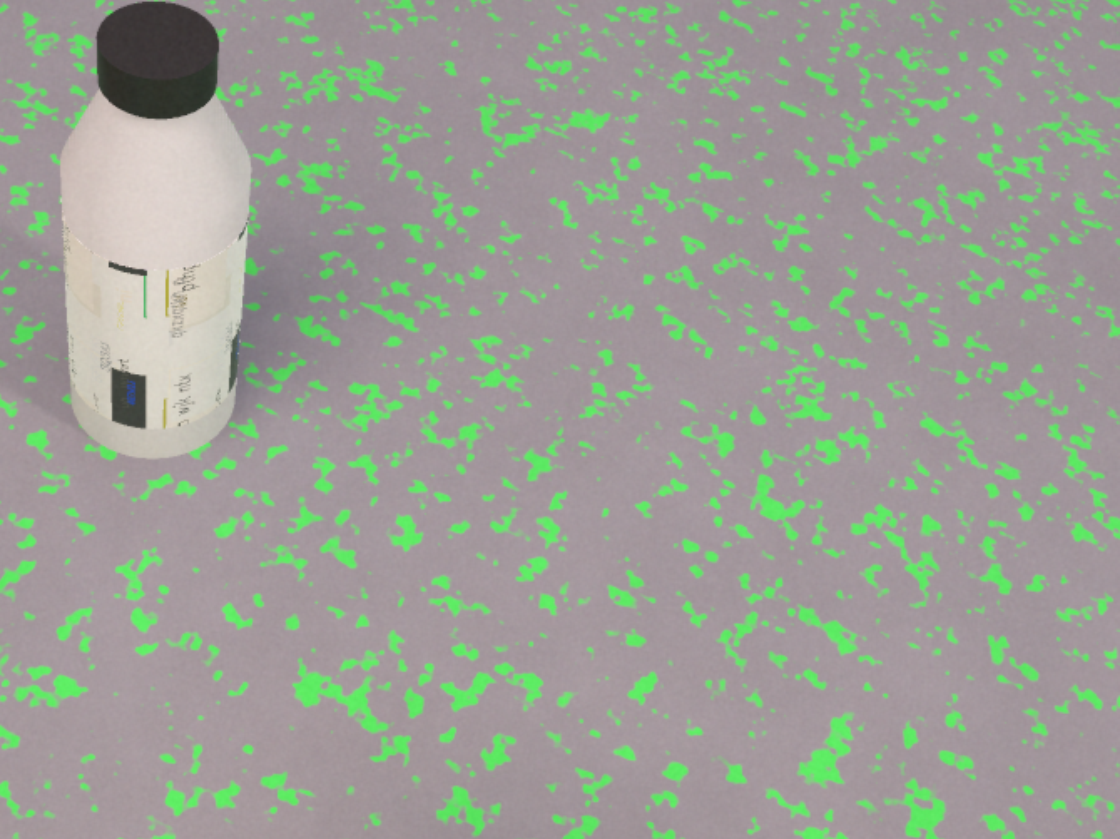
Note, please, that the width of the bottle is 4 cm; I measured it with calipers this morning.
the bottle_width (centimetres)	4
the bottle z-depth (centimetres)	36
